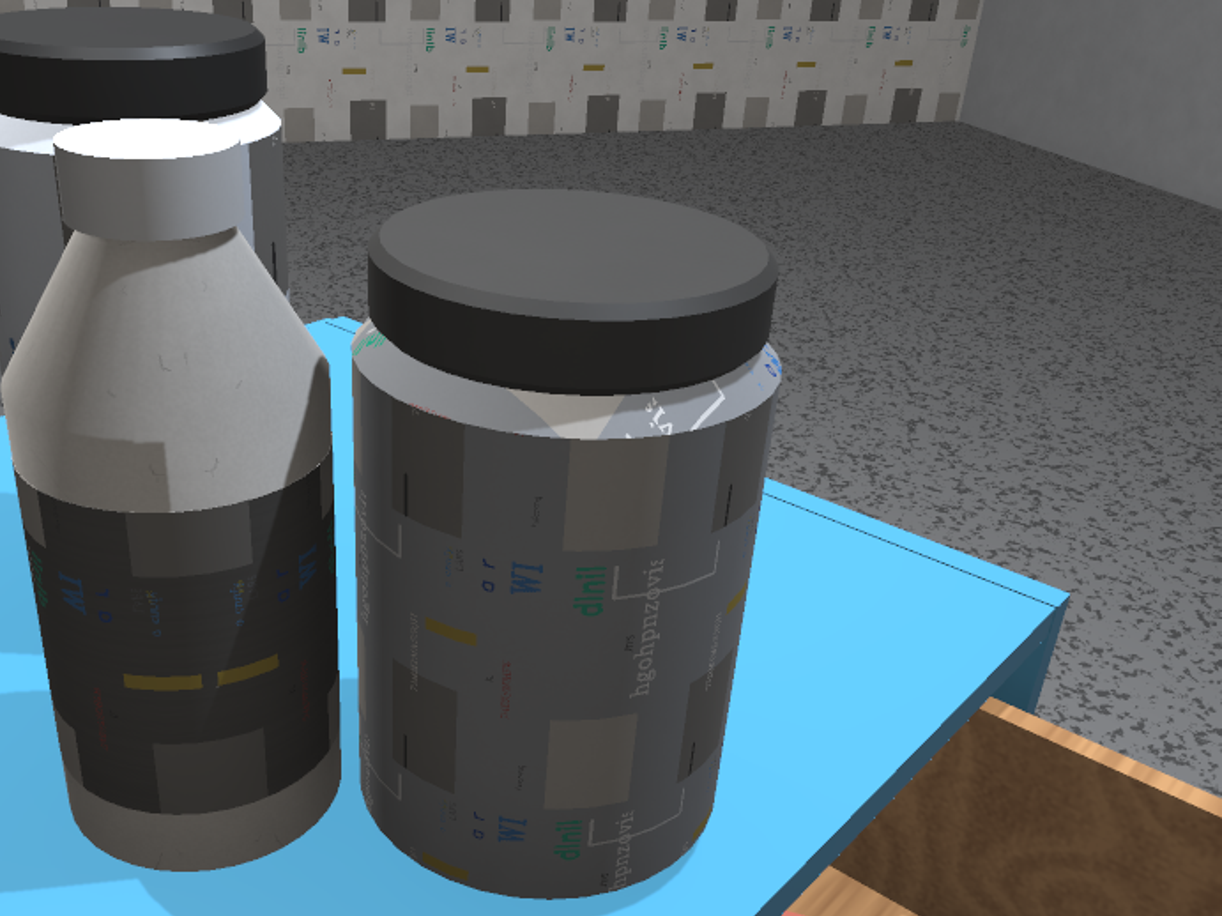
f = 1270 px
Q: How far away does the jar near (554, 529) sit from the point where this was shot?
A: 20.2cm
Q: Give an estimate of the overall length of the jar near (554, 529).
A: 13.4cm
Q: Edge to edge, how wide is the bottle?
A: 5.5cm
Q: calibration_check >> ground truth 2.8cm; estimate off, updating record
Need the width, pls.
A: 2.8cm
